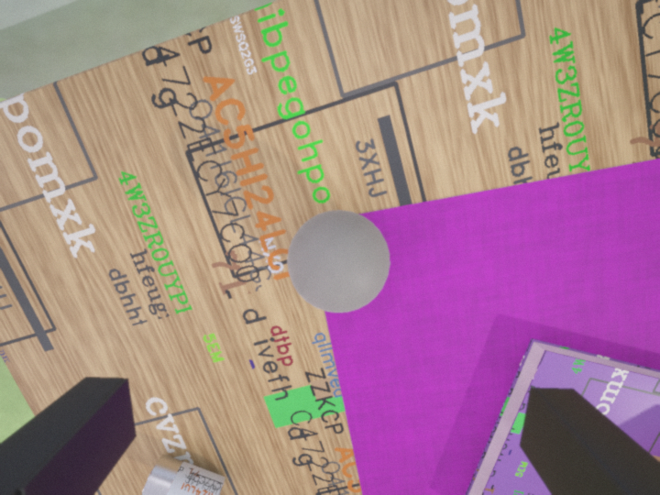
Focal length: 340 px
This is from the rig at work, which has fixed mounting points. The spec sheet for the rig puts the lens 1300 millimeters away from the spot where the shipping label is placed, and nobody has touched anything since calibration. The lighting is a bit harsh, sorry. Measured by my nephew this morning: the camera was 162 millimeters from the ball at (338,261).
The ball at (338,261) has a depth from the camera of 162 millimeters.
